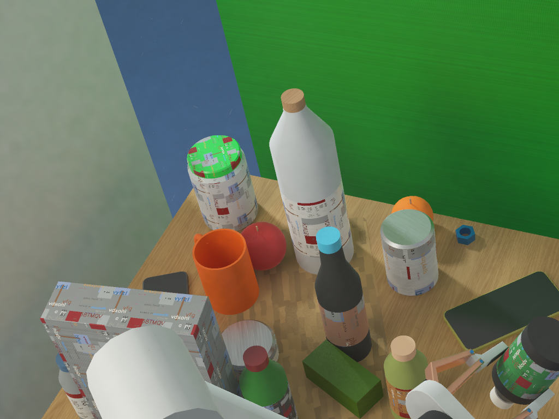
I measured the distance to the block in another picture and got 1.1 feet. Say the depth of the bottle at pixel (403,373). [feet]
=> 4.2 feet
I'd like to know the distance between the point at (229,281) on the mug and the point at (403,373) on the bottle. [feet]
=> 1 foot
